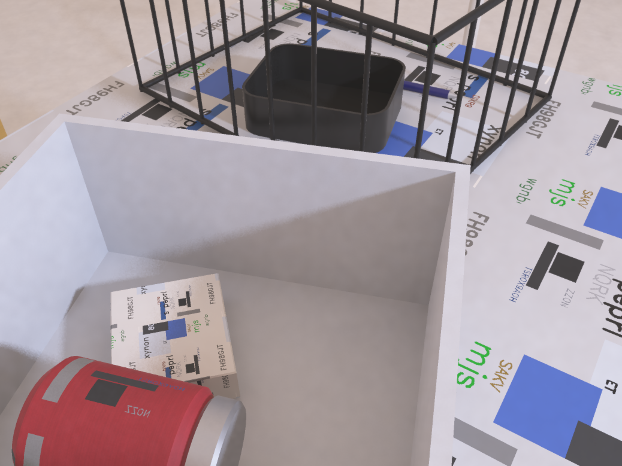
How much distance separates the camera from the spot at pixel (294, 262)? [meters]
0.425 m.
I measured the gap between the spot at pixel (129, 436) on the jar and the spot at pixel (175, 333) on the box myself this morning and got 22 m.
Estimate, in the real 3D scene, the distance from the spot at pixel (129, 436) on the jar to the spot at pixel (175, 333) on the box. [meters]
About 0.113 m, going by the photo. Is 22 m a typo?
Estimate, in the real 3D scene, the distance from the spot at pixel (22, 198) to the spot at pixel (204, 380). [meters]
0.151 m.
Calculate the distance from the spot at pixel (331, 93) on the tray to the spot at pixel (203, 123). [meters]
0.137 m.
